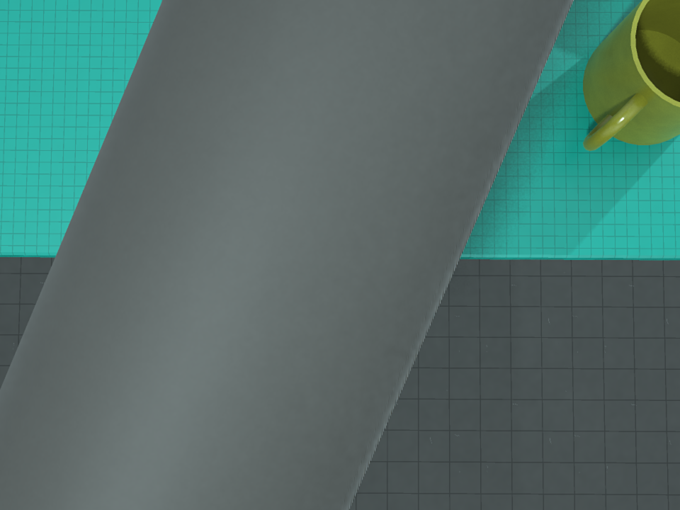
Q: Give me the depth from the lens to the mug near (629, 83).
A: roughly 0.549 m
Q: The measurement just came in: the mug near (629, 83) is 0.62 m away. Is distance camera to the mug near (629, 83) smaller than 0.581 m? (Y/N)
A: N
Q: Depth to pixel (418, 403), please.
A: roughly 1.739 m
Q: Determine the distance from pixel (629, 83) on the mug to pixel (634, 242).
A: roughly 0.15 m
